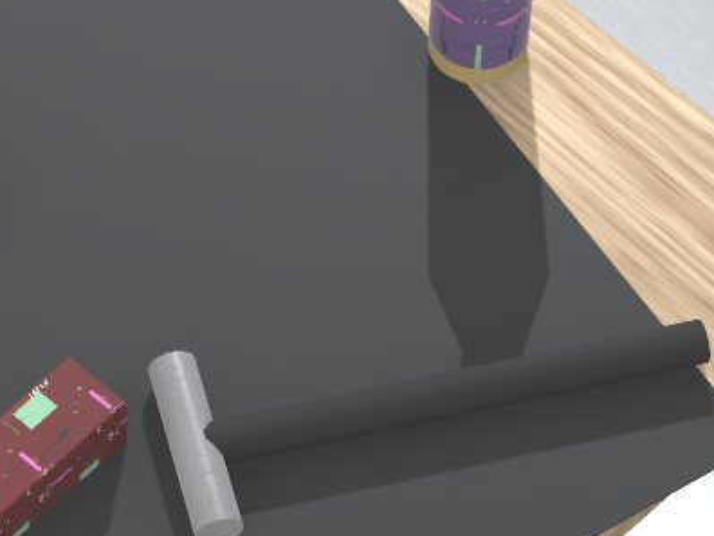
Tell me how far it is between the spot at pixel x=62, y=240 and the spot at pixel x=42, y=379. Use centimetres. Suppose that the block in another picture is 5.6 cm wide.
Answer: 12 cm
